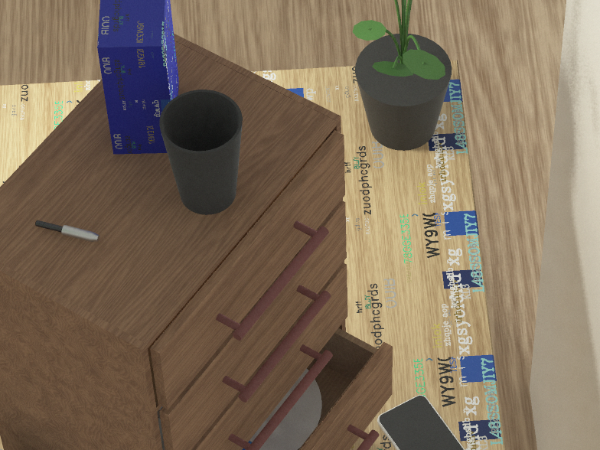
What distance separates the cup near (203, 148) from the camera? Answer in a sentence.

I'd estimate 2.29 metres.

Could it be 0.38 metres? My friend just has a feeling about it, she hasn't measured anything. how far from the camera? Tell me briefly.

Looks like 2.29 metres.

